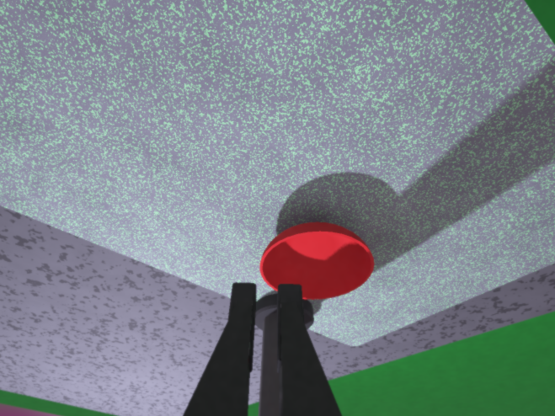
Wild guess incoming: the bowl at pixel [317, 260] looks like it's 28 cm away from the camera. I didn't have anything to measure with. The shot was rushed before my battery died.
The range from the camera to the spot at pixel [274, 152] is 26.7 cm.
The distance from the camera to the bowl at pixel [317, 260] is 36.6 cm.
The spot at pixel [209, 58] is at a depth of 21.3 cm.
